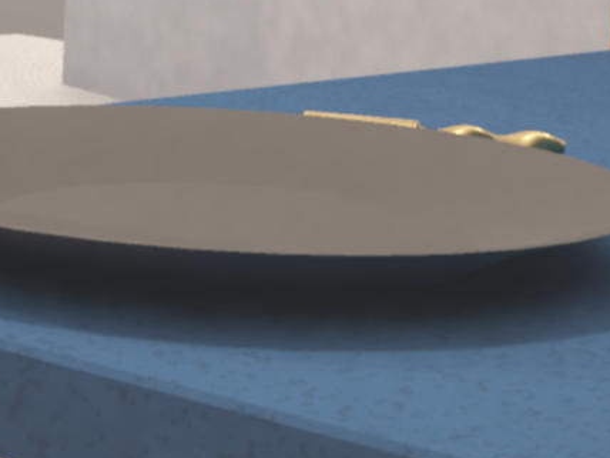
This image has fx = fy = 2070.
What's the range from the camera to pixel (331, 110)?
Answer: 935 millimeters
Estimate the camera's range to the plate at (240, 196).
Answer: 682 millimeters
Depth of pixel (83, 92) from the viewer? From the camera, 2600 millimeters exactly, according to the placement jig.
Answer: 2600 millimeters
